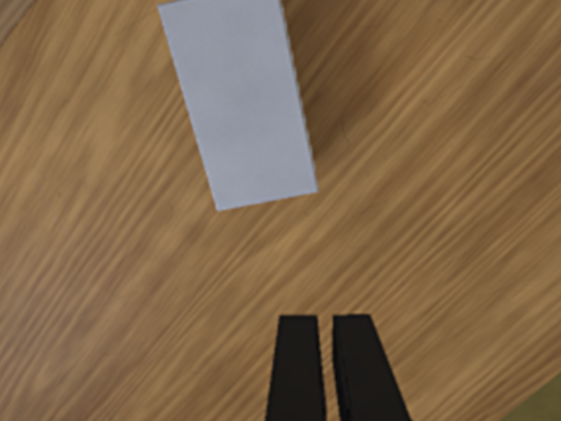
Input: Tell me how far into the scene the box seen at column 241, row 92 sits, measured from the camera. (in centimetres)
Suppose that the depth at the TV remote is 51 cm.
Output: 19.4
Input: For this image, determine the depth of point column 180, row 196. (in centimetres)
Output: 25.8
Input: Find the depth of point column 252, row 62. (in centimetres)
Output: 18.9
